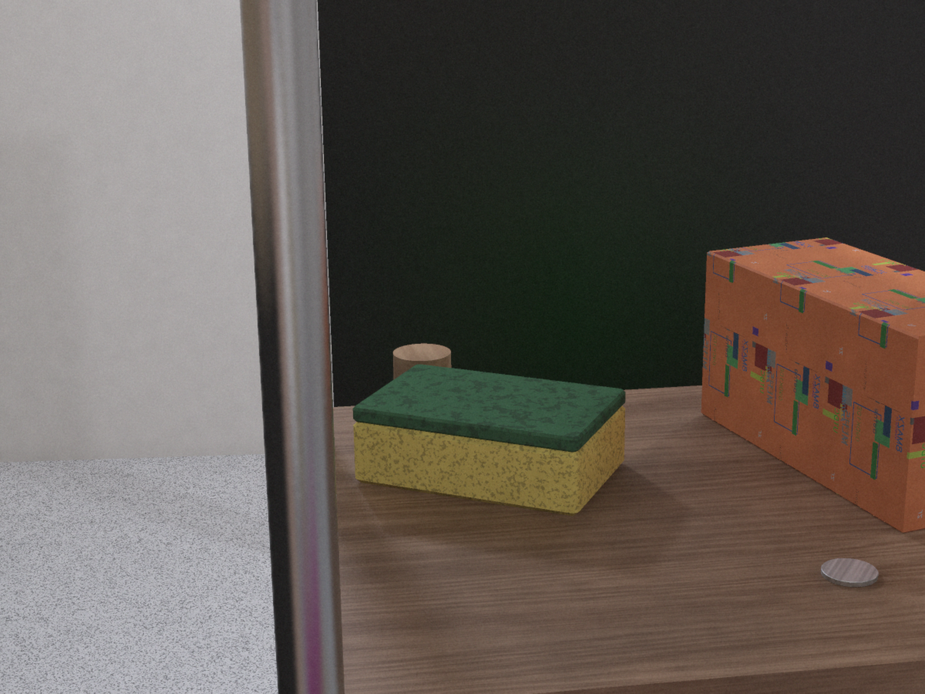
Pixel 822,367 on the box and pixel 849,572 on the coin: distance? approximately 10 centimetres
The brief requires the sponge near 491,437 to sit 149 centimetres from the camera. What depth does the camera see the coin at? approximately 51 centimetres
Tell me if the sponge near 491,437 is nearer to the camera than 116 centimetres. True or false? true
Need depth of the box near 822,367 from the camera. approximately 58 centimetres
